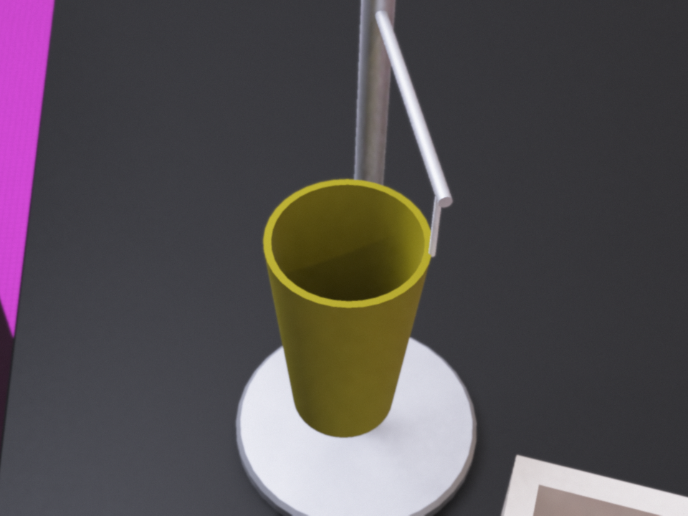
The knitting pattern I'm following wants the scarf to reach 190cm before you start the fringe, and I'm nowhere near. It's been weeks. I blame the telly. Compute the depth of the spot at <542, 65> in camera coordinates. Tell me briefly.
Depth: 98.6cm.

